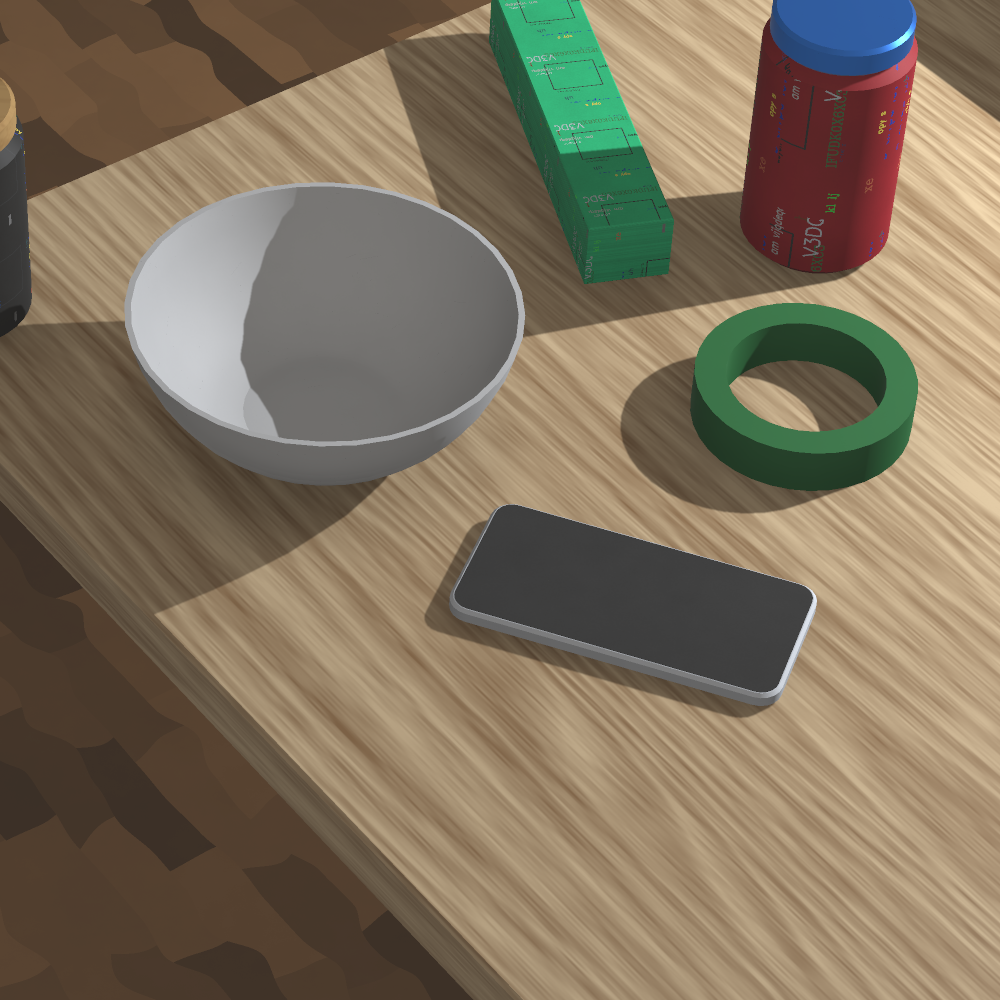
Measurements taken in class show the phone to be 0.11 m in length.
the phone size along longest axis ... 0.11 m
